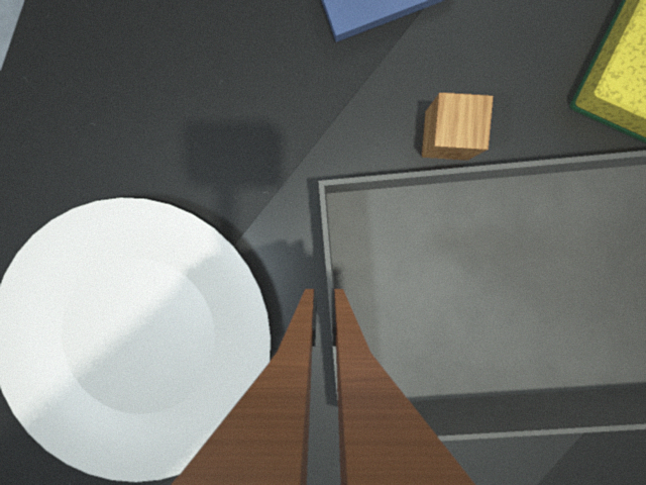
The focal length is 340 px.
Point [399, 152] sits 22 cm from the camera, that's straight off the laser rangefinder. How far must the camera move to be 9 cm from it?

13 cm

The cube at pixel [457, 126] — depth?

18.9 cm

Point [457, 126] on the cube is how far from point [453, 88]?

4.5 cm

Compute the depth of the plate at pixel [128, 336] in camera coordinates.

22.8 cm

